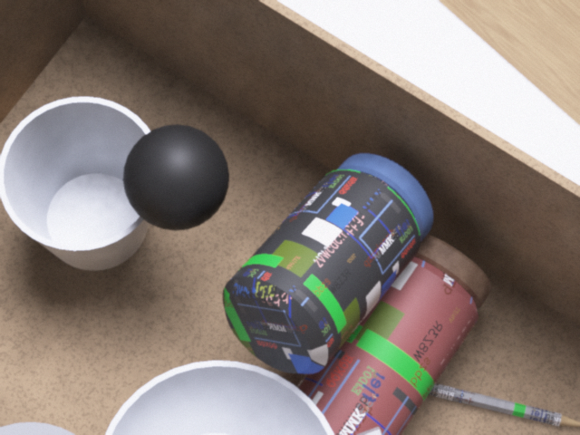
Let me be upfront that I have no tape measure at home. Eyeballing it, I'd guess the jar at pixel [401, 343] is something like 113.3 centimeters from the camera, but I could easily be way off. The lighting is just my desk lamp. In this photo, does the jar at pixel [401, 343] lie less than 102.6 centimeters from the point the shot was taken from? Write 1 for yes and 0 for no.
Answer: 1
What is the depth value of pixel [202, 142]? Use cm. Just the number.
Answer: 80.8
